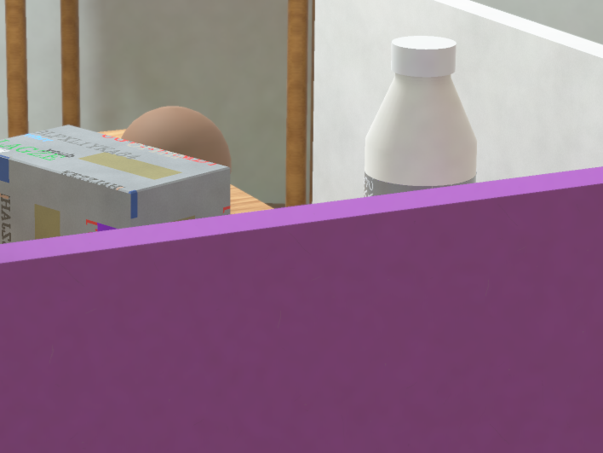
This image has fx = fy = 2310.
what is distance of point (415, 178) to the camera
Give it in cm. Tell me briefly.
Depth: 106.5 cm.
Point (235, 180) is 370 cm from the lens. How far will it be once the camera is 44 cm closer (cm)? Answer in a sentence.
That would be 326 cm.
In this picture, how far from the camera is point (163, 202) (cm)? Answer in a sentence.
The depth is 114.9 cm.
